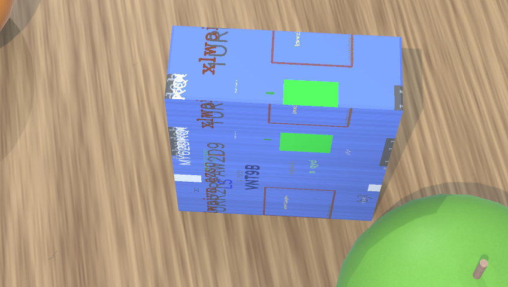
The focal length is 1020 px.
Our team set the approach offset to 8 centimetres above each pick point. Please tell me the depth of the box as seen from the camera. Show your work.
Real size: about 7.6 cm
Opposite edges: (167, 117), (397, 129)
Size in the image = sqrt((397 - 167)^2 + (129 - 117)^2) = 230 px
Distance = focal length * real size / size in the image = 1020 * 7.6 / 230 = 33.7 cm
